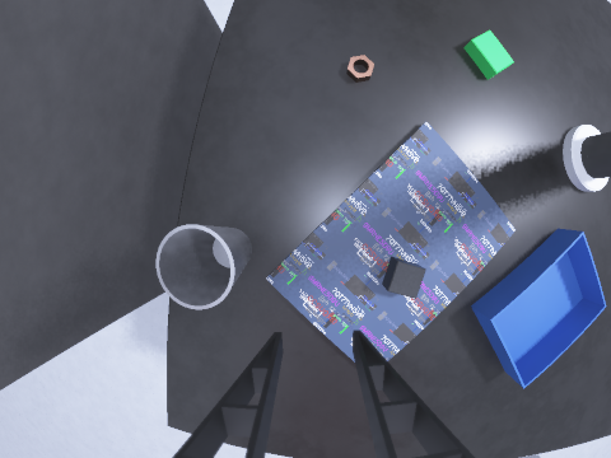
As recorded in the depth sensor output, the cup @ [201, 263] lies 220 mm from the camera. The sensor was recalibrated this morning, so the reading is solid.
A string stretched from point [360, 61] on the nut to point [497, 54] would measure 121 mm.
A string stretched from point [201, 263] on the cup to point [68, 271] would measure 271 mm.
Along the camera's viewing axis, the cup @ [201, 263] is 220 mm out.
